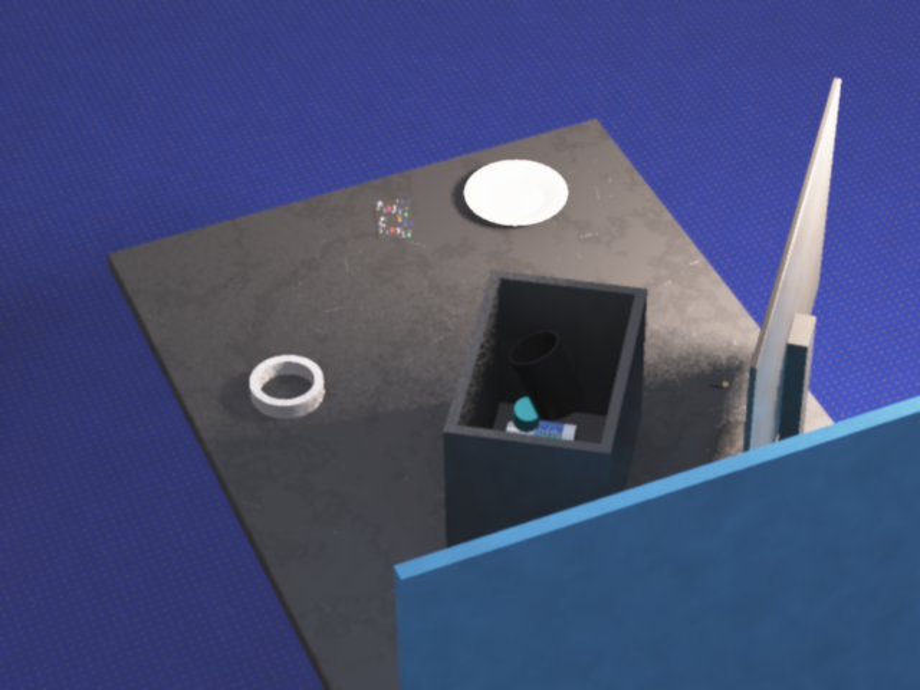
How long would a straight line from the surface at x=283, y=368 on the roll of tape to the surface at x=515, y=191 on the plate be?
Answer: 49 cm
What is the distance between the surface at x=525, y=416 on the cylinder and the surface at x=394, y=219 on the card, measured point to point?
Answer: 53 cm
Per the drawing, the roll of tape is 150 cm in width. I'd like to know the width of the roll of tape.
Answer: About 9 cm, going by the photo. Is 150 cm a typo?
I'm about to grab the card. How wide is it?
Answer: 5 cm
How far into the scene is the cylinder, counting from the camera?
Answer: 327 cm
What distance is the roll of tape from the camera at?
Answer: 345 cm
